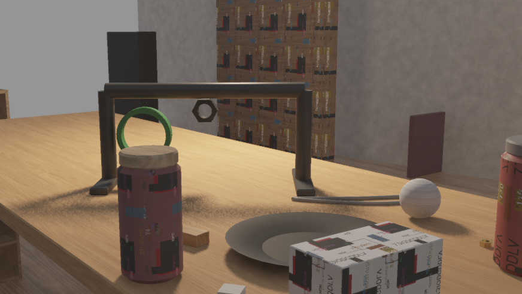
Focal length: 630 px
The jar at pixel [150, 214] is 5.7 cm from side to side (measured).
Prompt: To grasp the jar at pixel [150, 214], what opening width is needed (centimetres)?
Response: 5.7 cm

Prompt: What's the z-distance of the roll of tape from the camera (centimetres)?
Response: 91.6 cm

